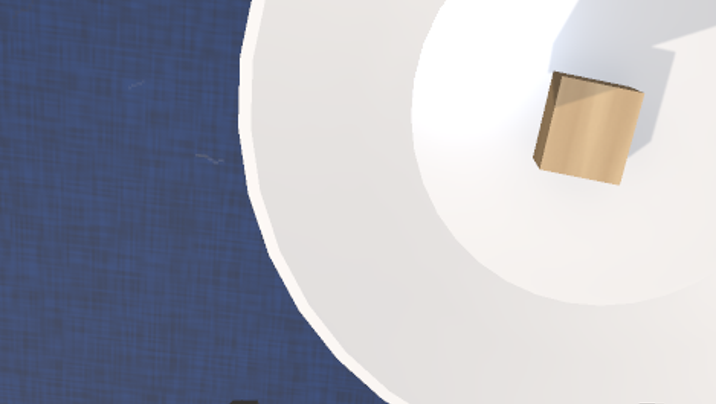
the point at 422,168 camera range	213mm
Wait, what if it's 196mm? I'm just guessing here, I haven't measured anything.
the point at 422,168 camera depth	213mm
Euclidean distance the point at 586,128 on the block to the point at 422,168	46mm
